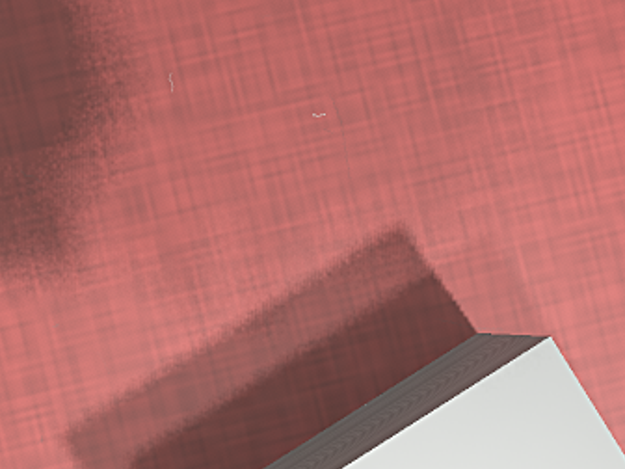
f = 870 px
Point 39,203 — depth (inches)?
10.3 inches
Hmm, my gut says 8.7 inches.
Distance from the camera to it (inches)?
10.3 inches
